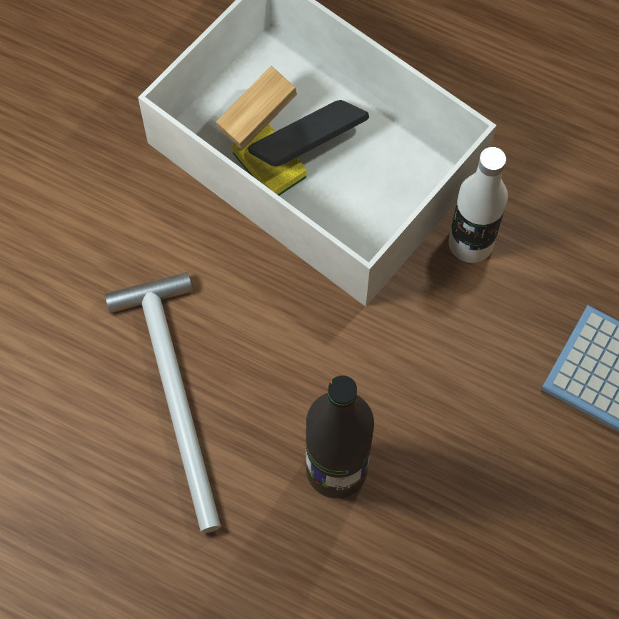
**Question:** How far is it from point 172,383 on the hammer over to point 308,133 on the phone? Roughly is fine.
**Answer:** 0.4 metres

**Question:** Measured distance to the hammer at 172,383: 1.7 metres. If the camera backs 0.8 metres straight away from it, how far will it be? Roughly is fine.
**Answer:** It works out to 2.5 metres.

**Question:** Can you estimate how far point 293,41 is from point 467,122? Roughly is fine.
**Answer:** Straight line: 0.3 metres.

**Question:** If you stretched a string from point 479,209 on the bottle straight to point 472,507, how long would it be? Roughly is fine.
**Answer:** It comes to 0.4 metres.

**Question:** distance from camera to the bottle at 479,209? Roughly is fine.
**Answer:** Depth: 1.7 metres.

